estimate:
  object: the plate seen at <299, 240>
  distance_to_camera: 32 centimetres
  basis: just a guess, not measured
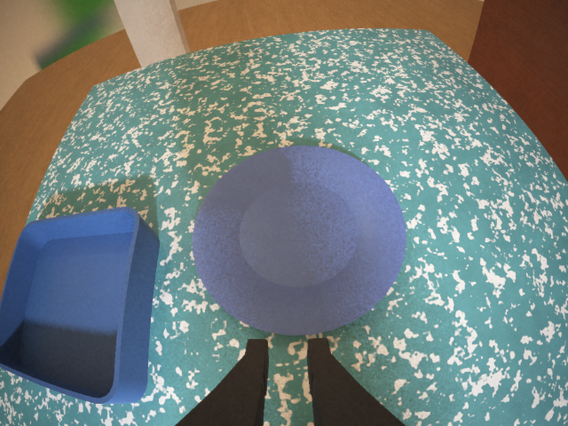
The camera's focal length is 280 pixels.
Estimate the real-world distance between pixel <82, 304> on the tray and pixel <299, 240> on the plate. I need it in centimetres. About 21.4 centimetres apart.
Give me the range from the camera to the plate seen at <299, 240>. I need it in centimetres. I'd say 22.8 centimetres.
